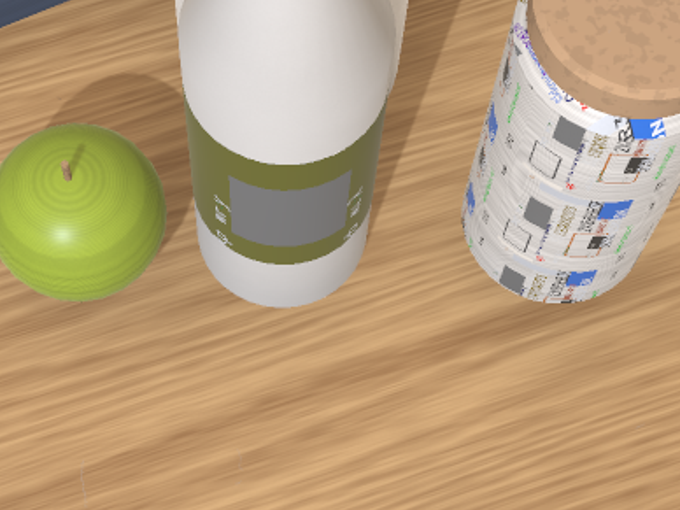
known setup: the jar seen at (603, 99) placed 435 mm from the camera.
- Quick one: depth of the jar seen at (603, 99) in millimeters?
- 435 mm
